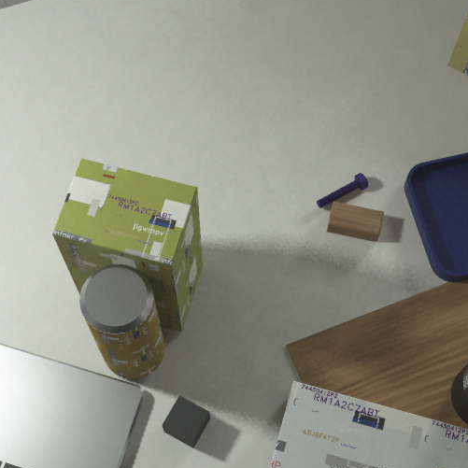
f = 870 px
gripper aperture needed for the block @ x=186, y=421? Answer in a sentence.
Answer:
It measures about 3.1 centimetres.
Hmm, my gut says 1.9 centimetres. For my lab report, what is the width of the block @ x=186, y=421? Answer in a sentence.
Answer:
I'd estimate 3.1 centimetres.
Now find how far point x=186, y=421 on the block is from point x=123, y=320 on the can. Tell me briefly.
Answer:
Somewhere around 12.4 centimetres.
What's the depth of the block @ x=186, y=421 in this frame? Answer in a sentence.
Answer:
That's 69.5 centimetres.
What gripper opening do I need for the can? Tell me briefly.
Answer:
Just about 4.8 centimetres.
